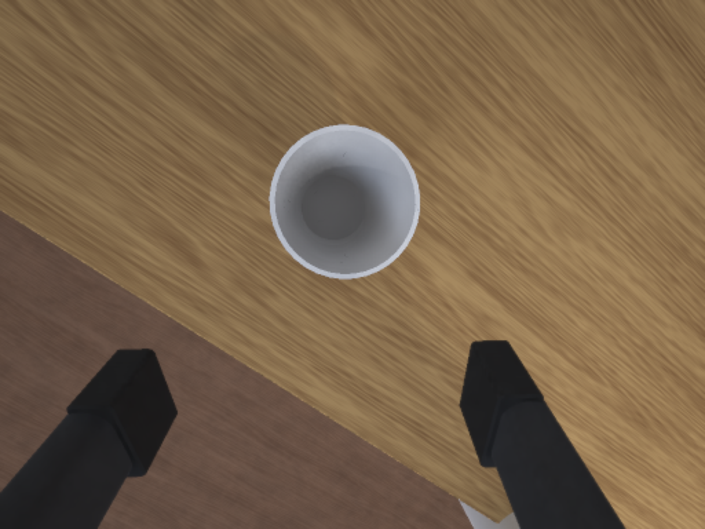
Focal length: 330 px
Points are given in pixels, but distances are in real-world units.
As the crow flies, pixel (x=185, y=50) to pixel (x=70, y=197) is 15.1 cm.
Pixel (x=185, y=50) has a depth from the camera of 26.7 cm.
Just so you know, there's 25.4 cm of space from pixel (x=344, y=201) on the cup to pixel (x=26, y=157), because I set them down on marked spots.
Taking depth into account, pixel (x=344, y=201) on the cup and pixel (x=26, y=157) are 25.4 cm apart.
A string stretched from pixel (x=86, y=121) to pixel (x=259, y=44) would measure 15.1 cm.
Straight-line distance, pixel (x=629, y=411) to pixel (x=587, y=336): 11.1 cm.
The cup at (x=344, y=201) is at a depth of 29.7 cm.
